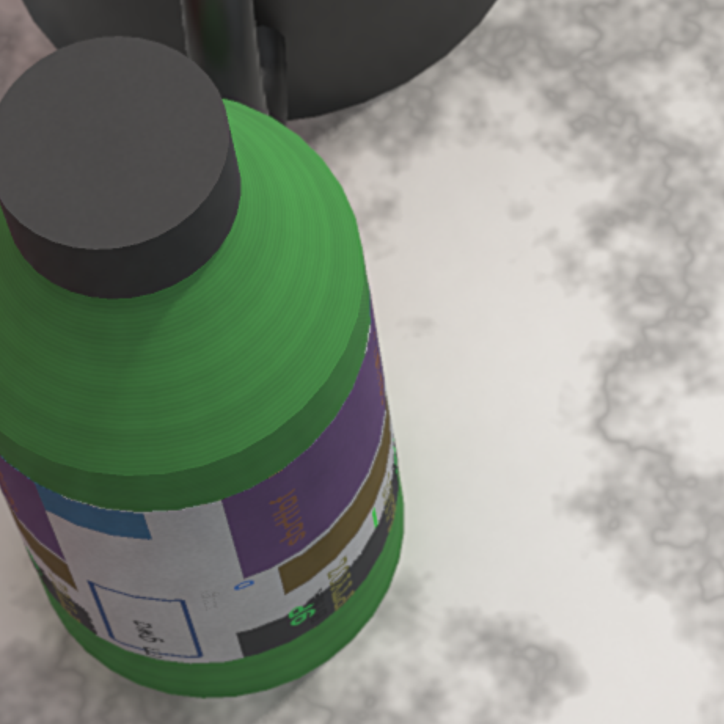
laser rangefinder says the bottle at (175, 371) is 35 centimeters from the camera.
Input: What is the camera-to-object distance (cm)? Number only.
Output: 35
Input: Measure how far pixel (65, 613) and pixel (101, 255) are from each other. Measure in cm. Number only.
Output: 8.9
